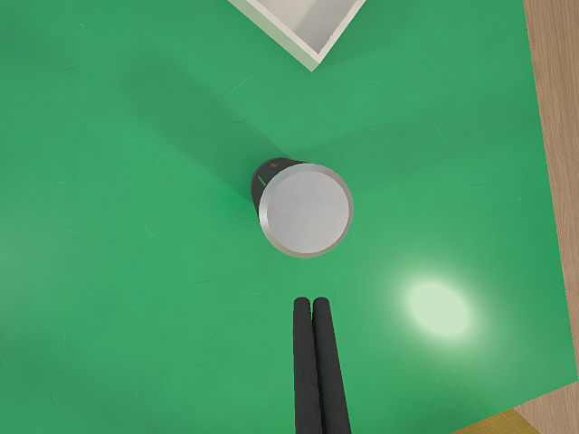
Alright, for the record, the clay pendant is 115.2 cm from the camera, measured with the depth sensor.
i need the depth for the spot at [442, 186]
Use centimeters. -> about 34.4 cm
